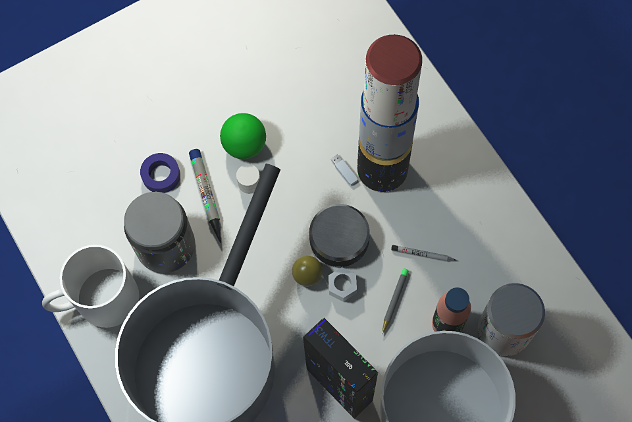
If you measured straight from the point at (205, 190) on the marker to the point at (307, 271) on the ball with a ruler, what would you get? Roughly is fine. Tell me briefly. I get 0.2 metres.
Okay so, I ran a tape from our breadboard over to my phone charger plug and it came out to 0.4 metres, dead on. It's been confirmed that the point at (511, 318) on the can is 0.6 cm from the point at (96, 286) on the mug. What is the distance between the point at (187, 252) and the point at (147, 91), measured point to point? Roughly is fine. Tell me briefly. Straight line: 0.3 metres.
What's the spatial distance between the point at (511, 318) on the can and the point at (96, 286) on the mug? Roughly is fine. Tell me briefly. Roughly 0.6 metres. The 0.6 cm figure must have the wrong number or unit.
